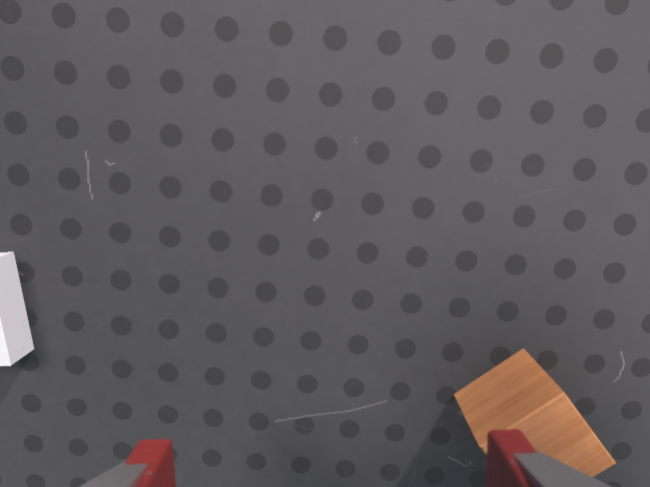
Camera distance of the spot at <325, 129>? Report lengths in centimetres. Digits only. 13.2
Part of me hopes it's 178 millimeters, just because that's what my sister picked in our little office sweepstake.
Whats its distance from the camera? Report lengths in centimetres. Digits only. 13.2
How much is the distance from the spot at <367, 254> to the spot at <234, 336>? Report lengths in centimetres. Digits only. 5.1
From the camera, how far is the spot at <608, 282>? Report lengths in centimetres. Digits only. 14.1
